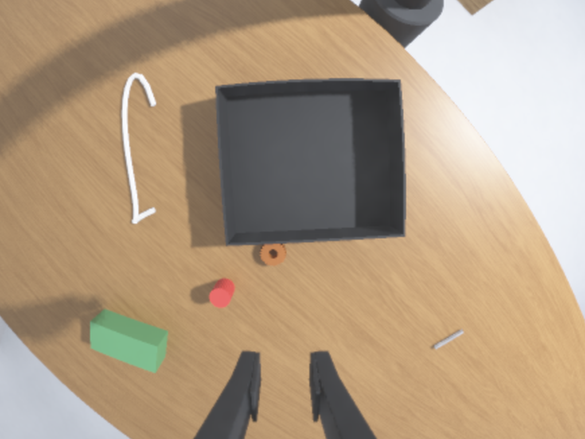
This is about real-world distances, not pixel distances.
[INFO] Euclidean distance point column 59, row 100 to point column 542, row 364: 83.7 centimeters
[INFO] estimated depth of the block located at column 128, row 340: 33.9 centimeters
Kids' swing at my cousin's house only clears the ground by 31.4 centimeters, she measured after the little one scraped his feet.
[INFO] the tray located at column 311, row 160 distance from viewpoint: 33.9 centimeters
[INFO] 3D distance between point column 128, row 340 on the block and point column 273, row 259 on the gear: 20.5 centimeters
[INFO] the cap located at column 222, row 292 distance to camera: 33.5 centimeters
